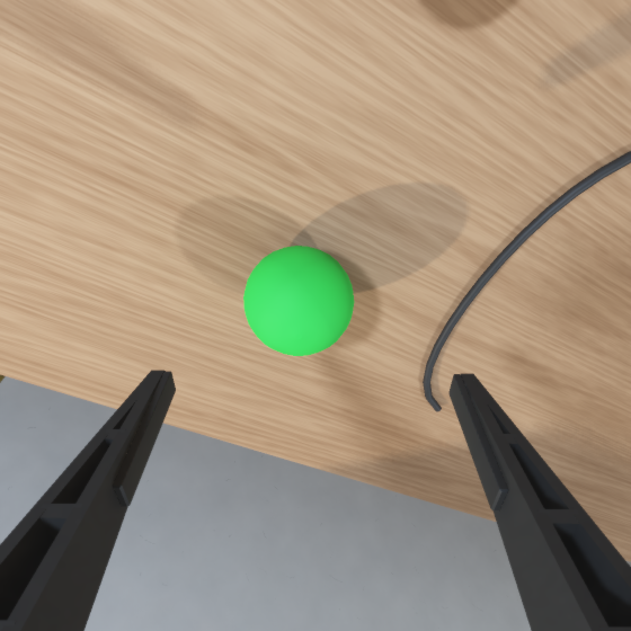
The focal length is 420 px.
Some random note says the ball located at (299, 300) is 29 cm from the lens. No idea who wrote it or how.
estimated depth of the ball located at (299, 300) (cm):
18.8
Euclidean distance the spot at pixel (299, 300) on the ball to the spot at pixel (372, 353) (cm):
10.6
